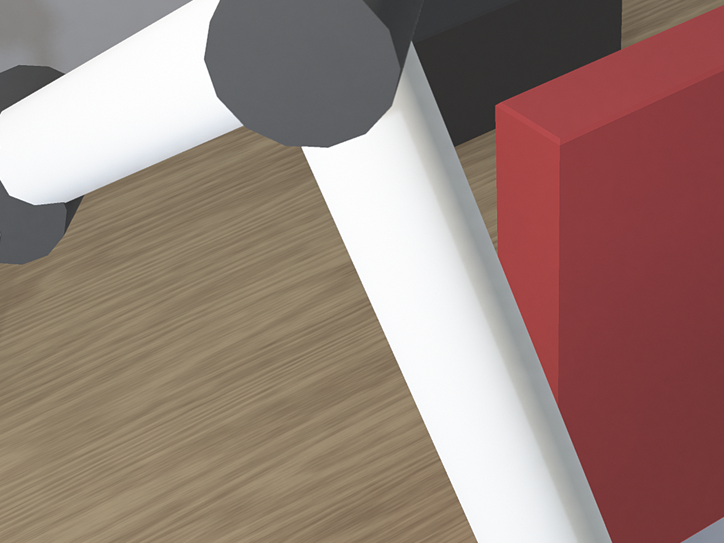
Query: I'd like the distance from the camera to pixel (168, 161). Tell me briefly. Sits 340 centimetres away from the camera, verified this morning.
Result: That's 340 centimetres.
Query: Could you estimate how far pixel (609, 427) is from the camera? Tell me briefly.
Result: The camera is 221.1 centimetres from pixel (609, 427).
